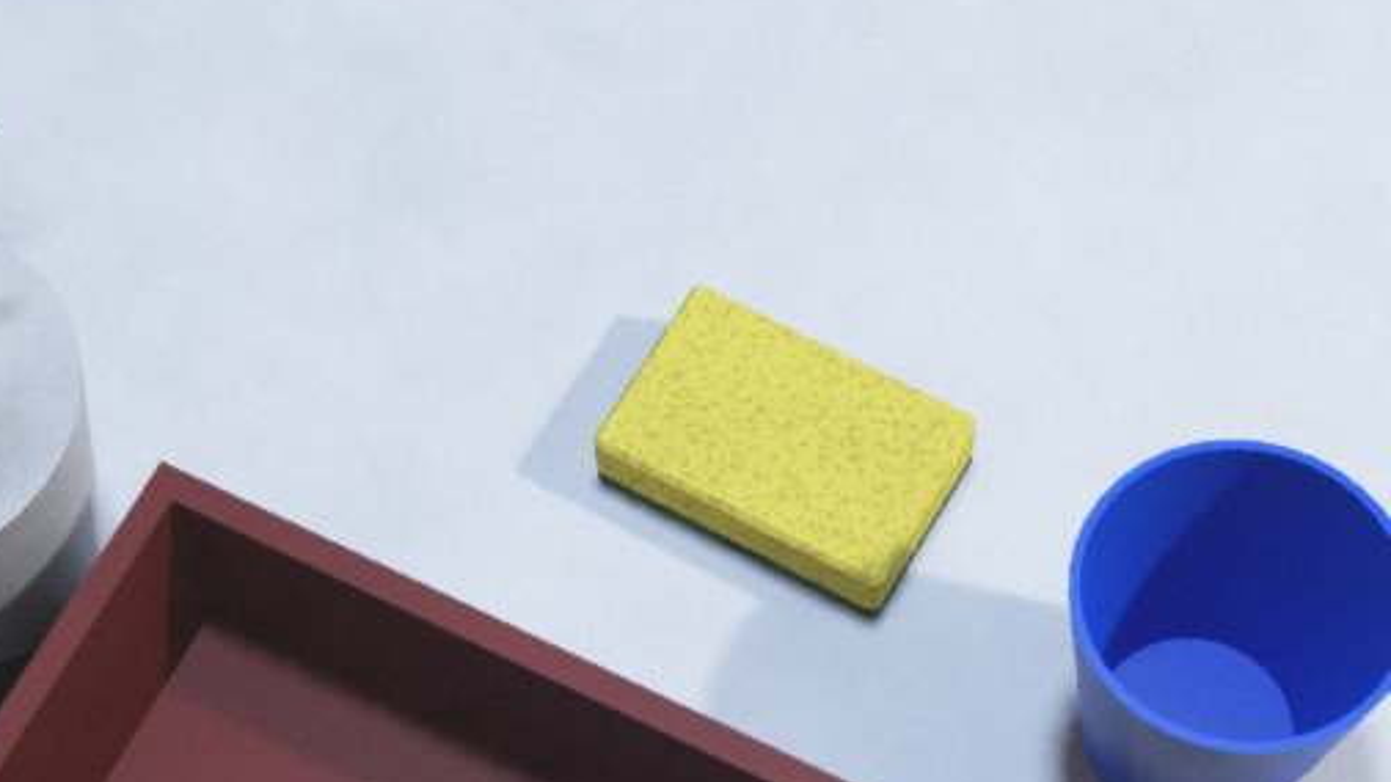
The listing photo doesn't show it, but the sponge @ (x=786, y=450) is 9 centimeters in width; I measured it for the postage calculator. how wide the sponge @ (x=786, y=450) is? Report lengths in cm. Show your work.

Actual size = 9.0 cm, as given
There's nothing to calculate: the width is 9.0 cm.
